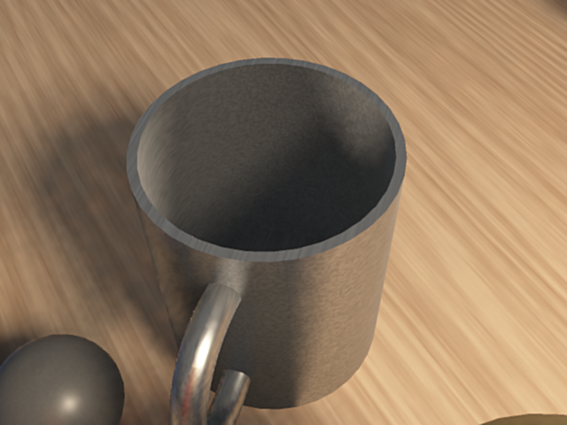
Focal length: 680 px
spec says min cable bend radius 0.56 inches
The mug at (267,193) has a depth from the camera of 10.5 inches.
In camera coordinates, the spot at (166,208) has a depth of 9.1 inches.
